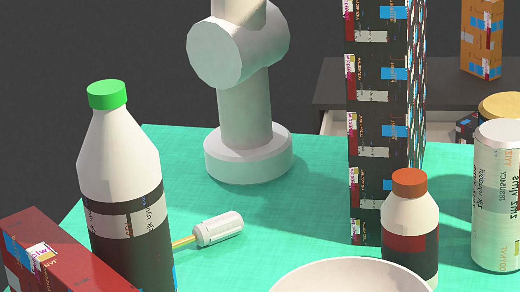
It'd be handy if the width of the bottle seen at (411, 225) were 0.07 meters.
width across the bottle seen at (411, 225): 0.05 meters
